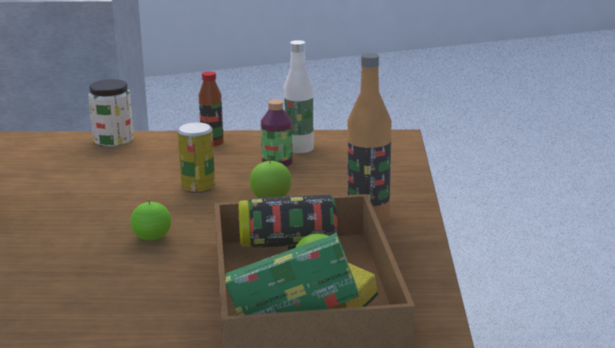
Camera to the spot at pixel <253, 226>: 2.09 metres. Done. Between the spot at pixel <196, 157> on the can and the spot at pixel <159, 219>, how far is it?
0.3 metres.
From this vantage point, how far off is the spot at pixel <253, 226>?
2.09 metres.
